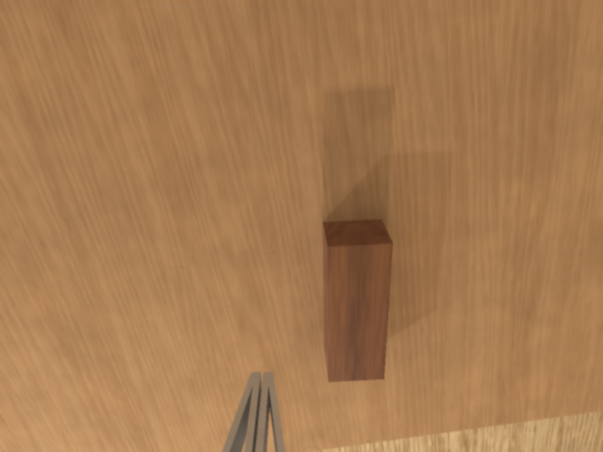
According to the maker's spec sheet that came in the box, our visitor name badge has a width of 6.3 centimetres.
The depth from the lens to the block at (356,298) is 33.6 centimetres.
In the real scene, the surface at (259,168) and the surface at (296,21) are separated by 10.2 centimetres, point to point.
